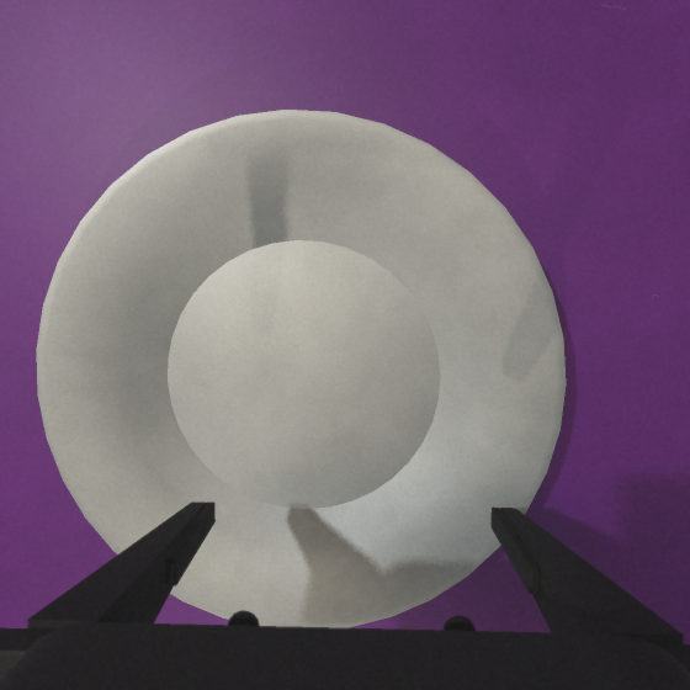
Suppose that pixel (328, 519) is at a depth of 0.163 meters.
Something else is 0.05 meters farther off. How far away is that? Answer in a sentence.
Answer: Going by the figure you gave, it's 0.213 meters.
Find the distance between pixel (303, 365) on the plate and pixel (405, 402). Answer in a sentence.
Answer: The straight-line distance between pixel (303, 365) on the plate and pixel (405, 402) is 0.036 meters.
